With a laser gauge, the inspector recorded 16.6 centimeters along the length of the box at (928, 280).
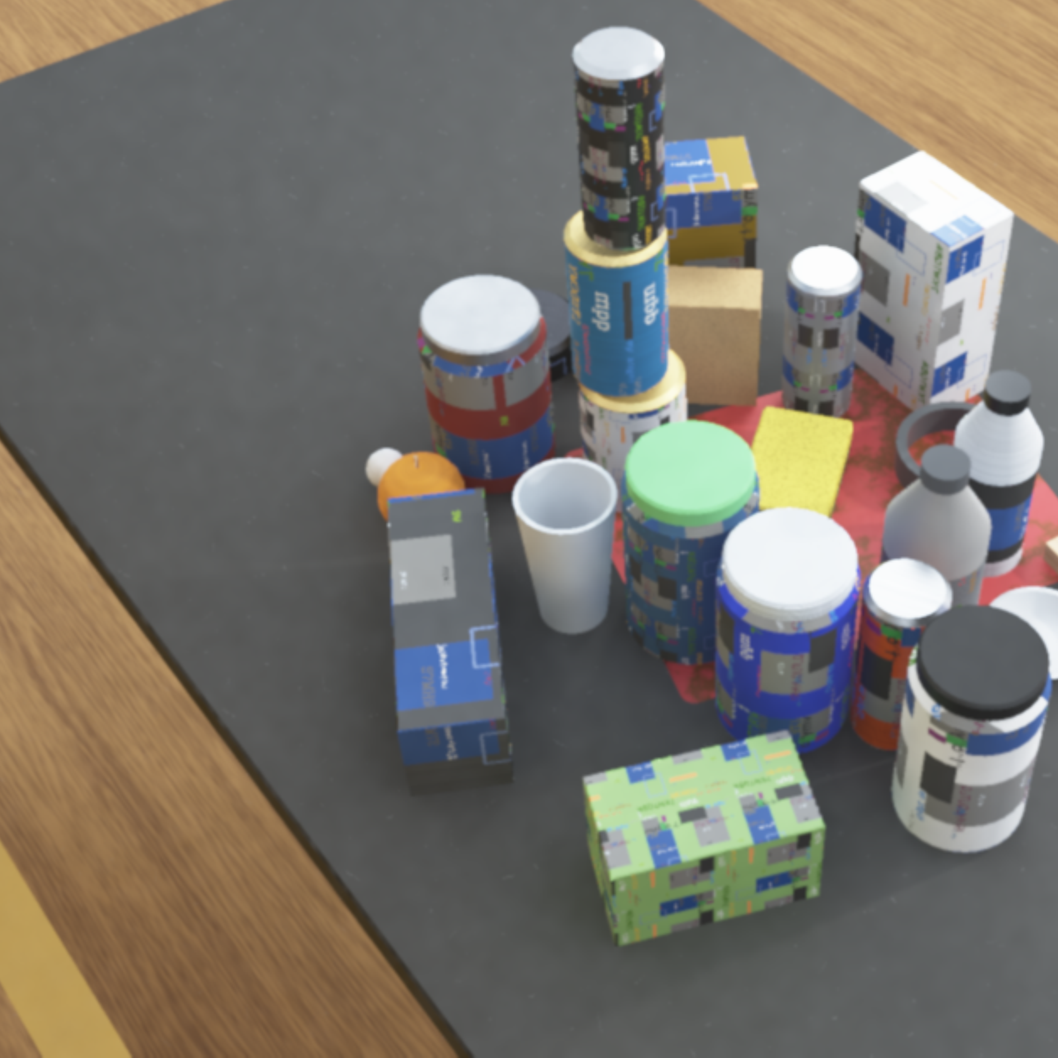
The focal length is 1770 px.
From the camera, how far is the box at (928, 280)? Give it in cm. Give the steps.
Actual size = 16.6 cm (given)
Edge pixels: (919, 407), (938, 164)
Size in pixels = √((938 − 919)² + (407 − 164)²) = 244 px
Distance from the camera = focal length × actual size ÷ size in pixels = 1770 × 16.6 ÷ 244 = 120.4 cm
